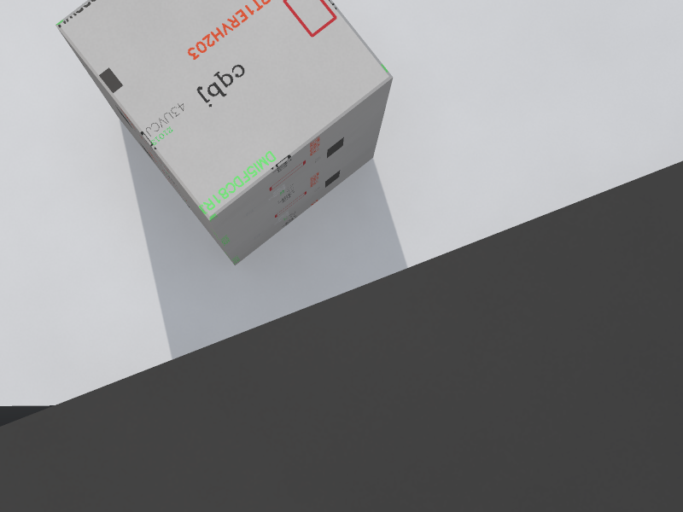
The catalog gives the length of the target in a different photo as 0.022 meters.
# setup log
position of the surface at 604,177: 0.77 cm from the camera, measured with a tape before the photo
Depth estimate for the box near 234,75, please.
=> 0.574 meters
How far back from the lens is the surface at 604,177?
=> 0.77 cm can't be right. It looks like about 0.766 meters.
